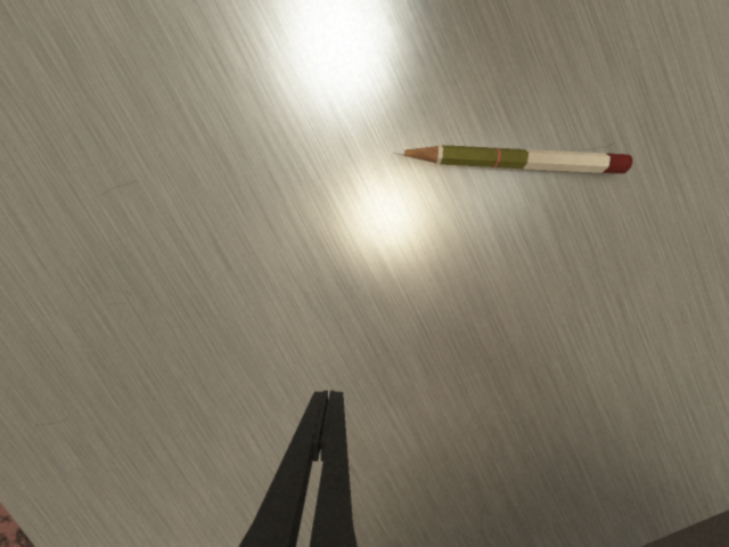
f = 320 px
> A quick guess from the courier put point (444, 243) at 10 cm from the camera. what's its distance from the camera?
18.4 cm
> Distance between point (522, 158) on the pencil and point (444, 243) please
5.8 cm
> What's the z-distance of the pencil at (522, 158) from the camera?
16.8 cm
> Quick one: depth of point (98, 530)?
21.1 cm
